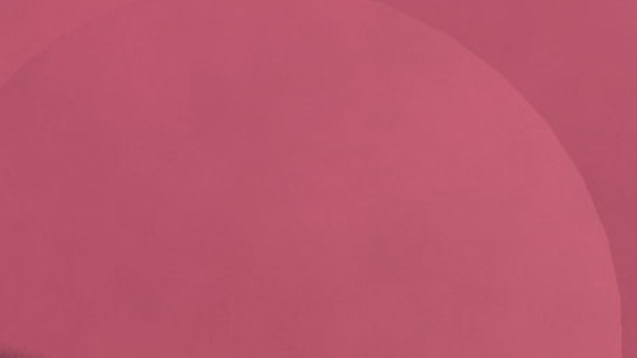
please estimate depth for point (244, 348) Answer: 164 mm
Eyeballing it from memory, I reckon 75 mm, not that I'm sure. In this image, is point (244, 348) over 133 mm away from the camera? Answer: yes
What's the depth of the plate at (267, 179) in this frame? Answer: 160 mm
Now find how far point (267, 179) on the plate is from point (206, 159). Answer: 13 mm
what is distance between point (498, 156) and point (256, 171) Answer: 50 mm
